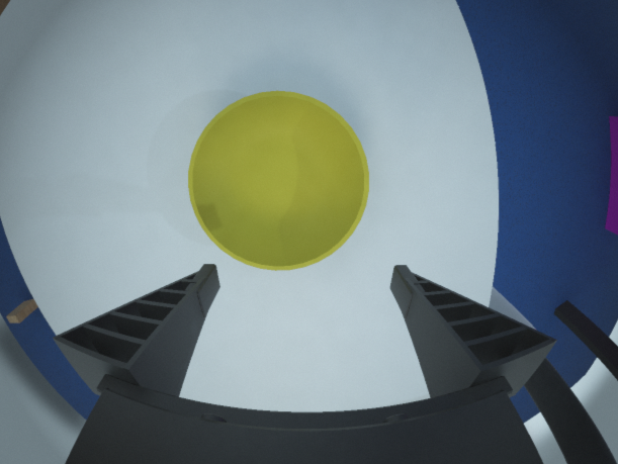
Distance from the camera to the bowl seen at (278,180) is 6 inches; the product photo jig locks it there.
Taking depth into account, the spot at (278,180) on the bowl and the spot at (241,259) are 2.2 inches apart.
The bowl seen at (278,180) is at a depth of 6 inches.
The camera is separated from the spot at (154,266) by 7 inches.
